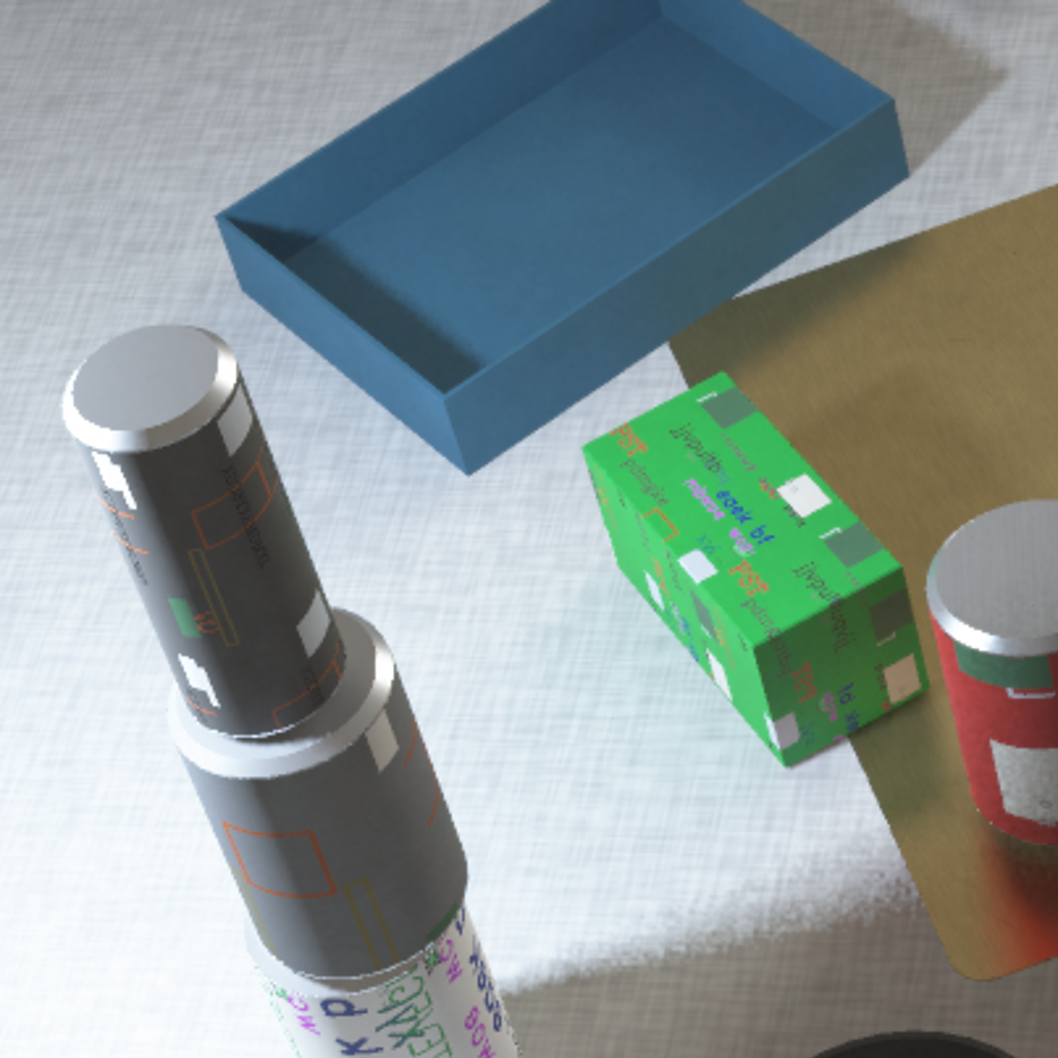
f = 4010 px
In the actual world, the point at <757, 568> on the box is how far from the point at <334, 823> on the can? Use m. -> 0.26
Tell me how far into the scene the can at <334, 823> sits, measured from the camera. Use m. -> 1.26
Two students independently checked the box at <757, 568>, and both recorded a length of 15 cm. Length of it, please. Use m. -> 0.15
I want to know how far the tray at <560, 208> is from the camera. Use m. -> 1.74
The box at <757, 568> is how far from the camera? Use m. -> 1.47
